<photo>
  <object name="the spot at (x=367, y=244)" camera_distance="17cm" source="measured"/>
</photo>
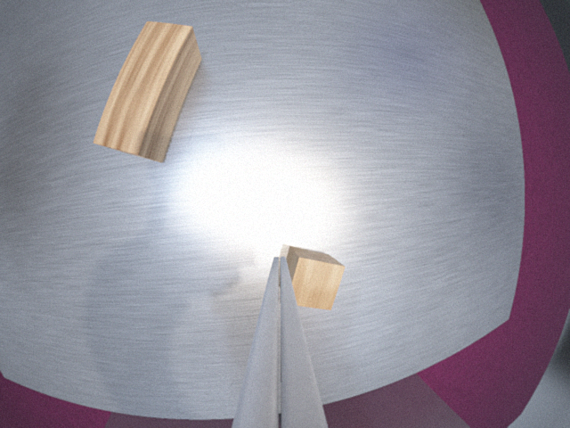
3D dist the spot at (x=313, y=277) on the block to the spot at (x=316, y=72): 14cm
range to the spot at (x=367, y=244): 17cm
